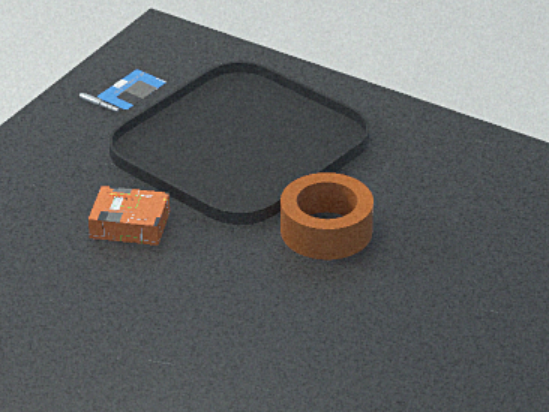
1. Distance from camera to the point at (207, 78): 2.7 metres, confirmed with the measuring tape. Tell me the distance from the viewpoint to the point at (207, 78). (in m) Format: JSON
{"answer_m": 2.7}
